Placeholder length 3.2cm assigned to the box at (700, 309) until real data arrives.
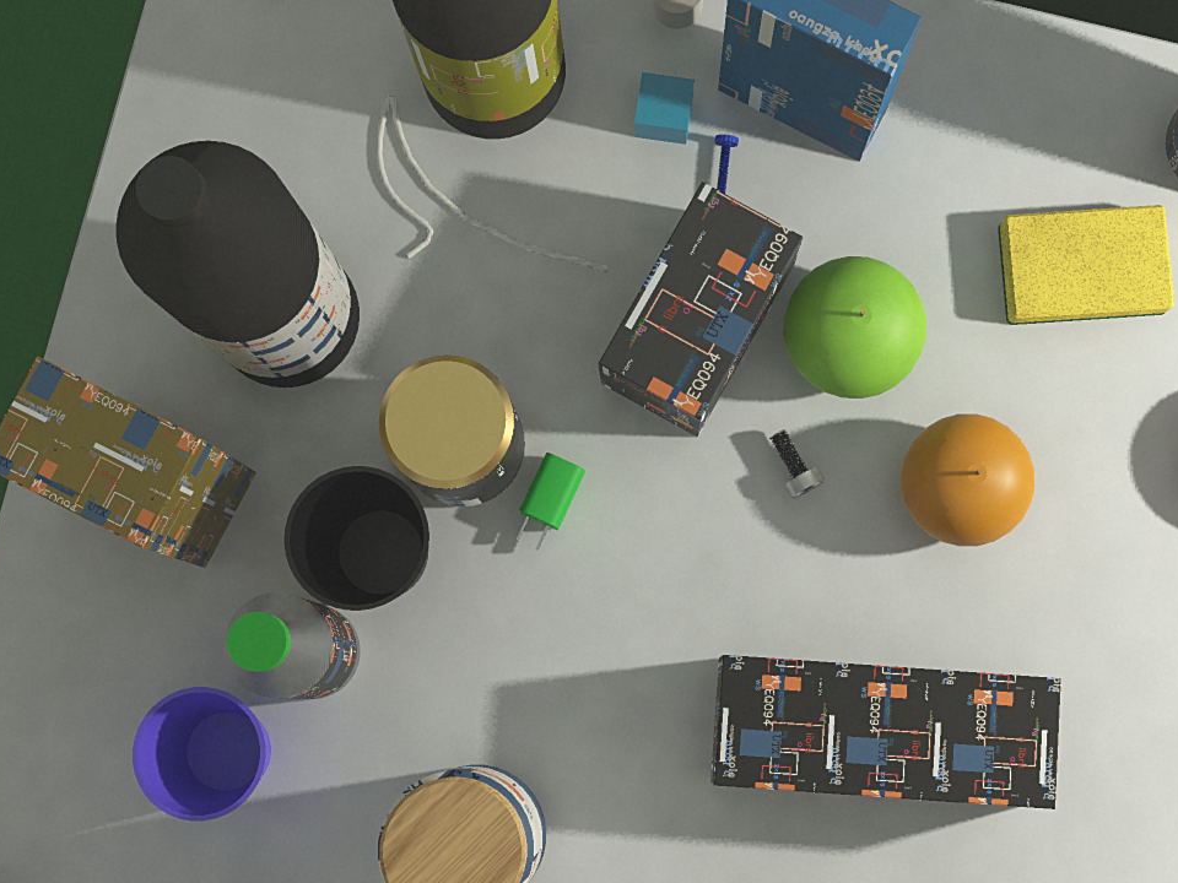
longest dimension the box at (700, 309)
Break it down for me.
Distance from the camera ≈ 120.6 cm
Opposite edges: (644, 406), (754, 211)
Size in the image = √((754 − 644)² + (406 − 211)²) = 224 px
Focal length ≈ 2100 px
Real size = distance from the camera × size in the image / focal length = 120.6 × 224 / 2100 = 12.9 cm
